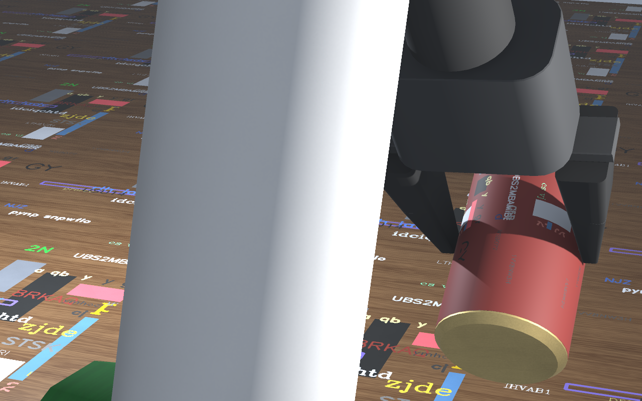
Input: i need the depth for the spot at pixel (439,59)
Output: 52 centimeters.
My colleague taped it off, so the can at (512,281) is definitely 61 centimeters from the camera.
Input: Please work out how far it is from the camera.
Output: That's 61 centimeters.
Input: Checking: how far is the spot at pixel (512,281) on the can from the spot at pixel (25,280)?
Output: I get 66 centimeters.
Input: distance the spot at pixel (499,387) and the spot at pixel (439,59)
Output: Straight line: 50 centimeters.
